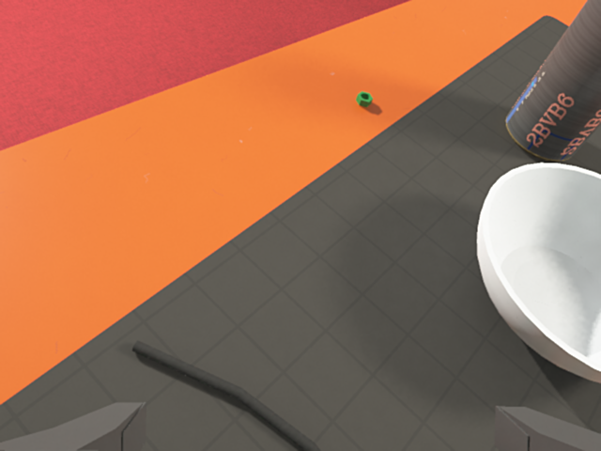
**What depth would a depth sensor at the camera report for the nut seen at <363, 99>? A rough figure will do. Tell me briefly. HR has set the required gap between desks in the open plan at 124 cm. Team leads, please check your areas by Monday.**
The camera is 35 cm from the nut seen at <363, 99>.

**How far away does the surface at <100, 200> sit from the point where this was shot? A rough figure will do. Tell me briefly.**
26 cm.

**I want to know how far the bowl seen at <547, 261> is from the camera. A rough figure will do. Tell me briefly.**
Approximately 30 cm.

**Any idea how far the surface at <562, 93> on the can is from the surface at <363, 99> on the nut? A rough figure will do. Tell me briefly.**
Around 12 cm, point to point.

